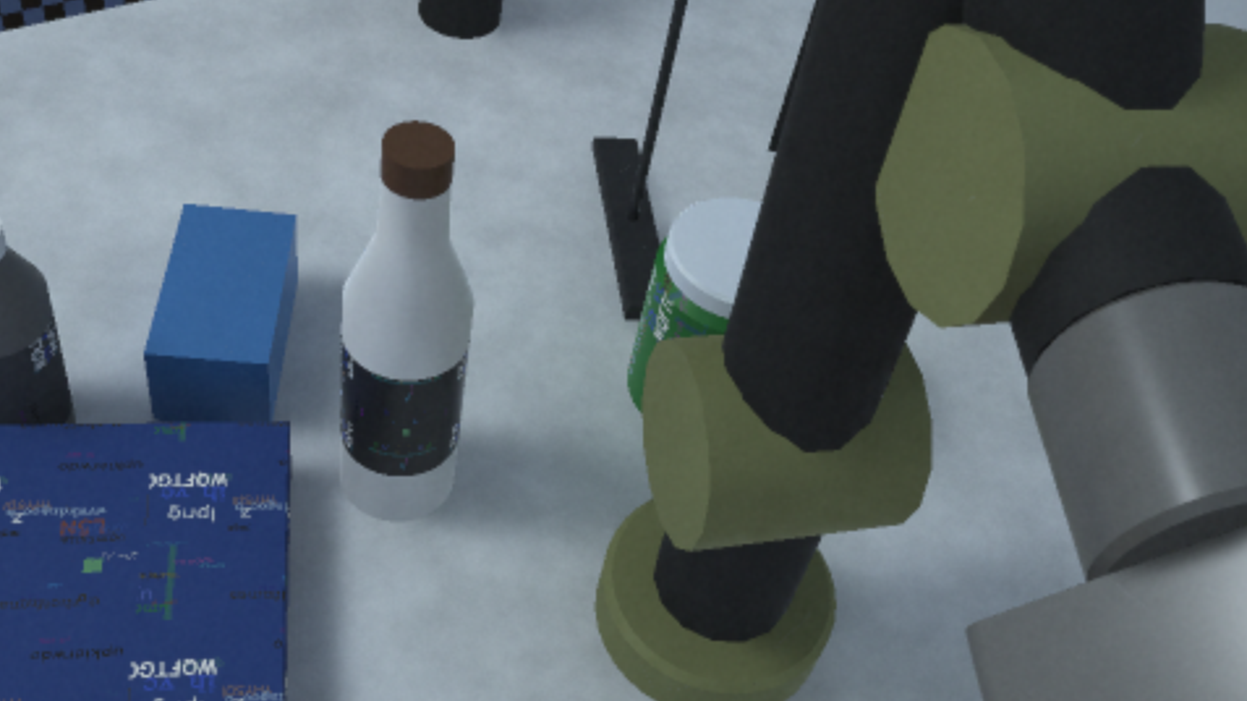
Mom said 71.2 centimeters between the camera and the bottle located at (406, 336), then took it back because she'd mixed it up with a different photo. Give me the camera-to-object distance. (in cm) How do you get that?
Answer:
Physical size ≈ 5.7 cm
Endpoints: (342, 318), (470, 322)
Apparent size = √((470 − 342)² + (322 − 318)²) = 128 px
Focal length ≈ 1380 px
Distance from the camera = focal length × physical size ÷ apparent size = 1380 × 5.7 ÷ 128 = 61.5 cm
